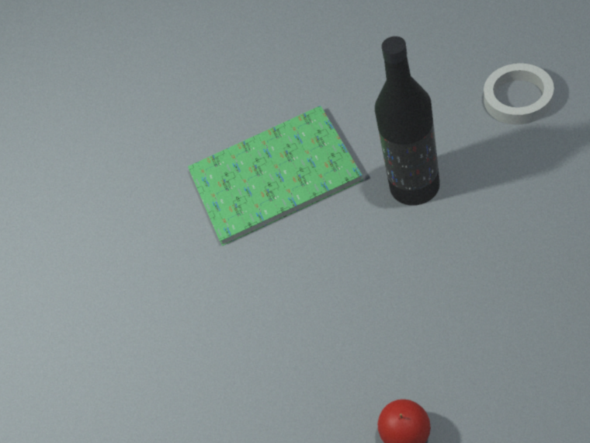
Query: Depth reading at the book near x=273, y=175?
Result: 1.335 m.
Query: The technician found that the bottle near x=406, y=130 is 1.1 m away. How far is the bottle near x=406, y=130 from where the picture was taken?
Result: That's given as 1.1 m.
